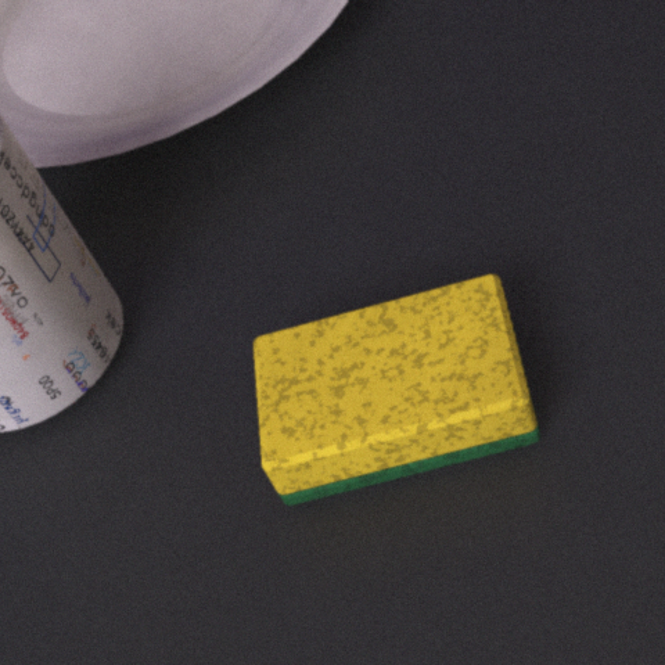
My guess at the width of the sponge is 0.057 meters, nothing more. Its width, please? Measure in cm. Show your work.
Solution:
Depth ~ 42.8 cm
Edges: (365, 307), (407, 474)
Apparent size = sqrt((407 - 365)**2 + (474 - 307)**2) = 172 px
Focal length ~ 1280 px
Real size = depth * apparent size / focal length = 42.8 * 172 / 1280 = 5.8 cm
